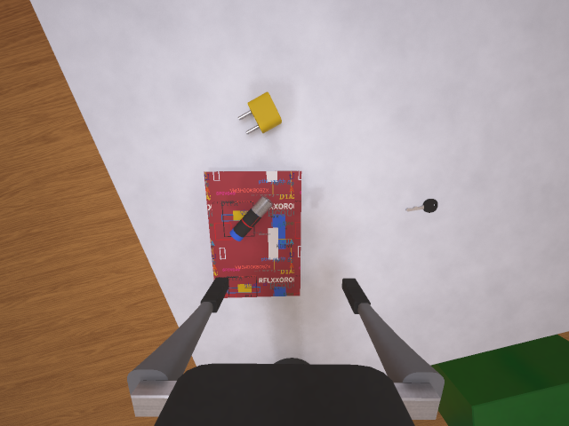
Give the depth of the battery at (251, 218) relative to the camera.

9.7 inches

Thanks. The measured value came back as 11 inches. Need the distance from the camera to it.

11 inches

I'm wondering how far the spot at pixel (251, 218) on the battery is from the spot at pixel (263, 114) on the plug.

5.7 inches

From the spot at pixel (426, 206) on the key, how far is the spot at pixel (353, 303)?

11 inches

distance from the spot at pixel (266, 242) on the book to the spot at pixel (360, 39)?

12.6 inches

